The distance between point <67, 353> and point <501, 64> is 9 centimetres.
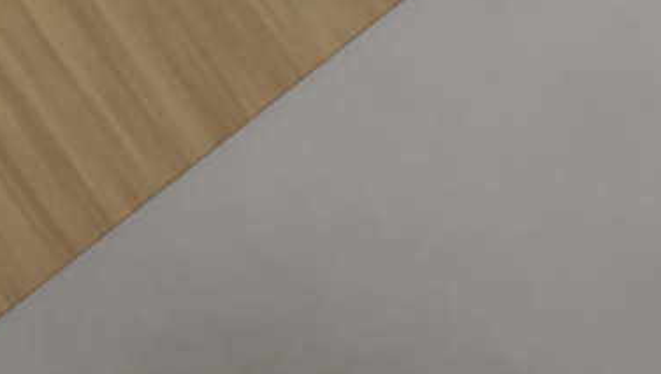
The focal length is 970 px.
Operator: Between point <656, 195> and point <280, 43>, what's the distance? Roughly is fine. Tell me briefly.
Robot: Between point <656, 195> and point <280, 43>, the distance is 6 centimetres.
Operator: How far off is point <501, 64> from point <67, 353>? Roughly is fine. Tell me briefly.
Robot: The direct distance between point <67, 353> and point <501, 64> works out to 9 centimetres.
